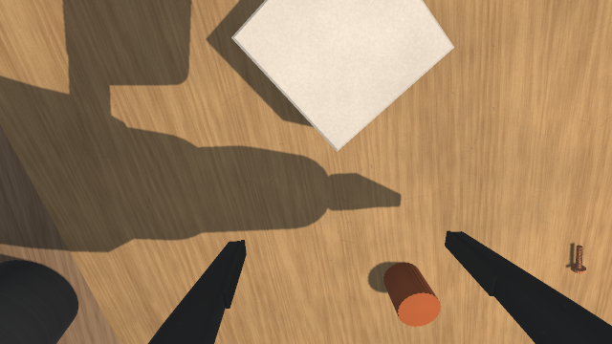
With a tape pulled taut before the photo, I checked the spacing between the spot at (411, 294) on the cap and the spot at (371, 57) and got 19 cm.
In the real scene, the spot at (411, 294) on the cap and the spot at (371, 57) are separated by 19 cm, point to point.
